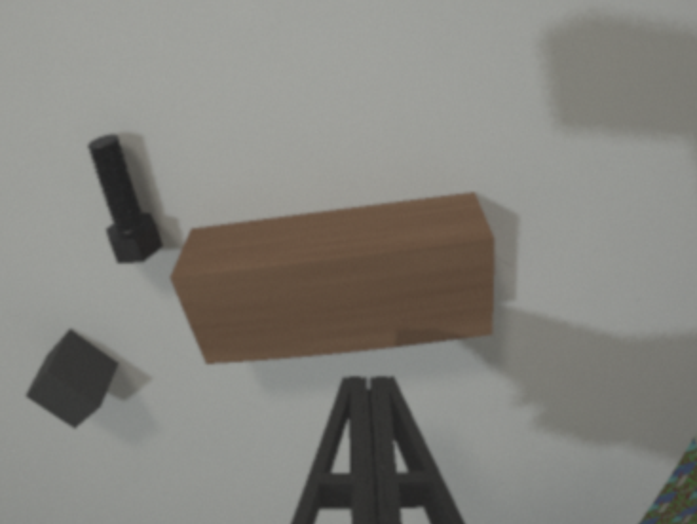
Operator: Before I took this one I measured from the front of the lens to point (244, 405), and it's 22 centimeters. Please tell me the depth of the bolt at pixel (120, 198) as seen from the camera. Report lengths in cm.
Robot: The z-distance from the camera to the bolt at pixel (120, 198) is 14.9 centimeters.
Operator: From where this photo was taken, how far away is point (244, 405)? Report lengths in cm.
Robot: The distance between the lens and point (244, 405) is 22 centimeters.
